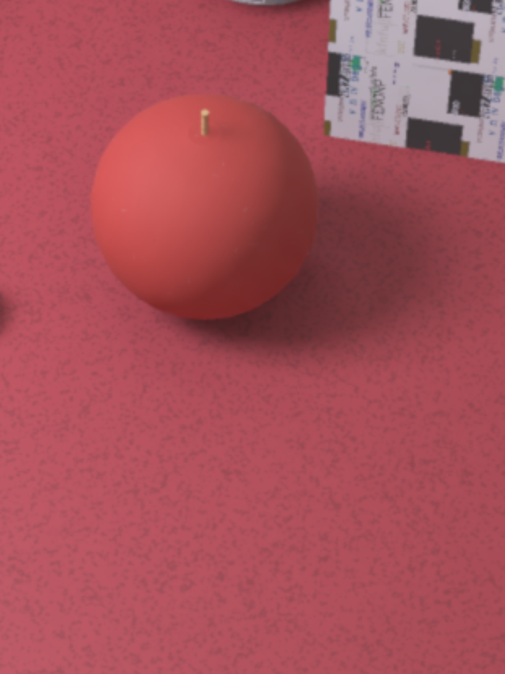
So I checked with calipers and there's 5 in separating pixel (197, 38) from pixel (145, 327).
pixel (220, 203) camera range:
30 in.
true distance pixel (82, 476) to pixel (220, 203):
4 in.
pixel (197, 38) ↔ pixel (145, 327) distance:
5 in.
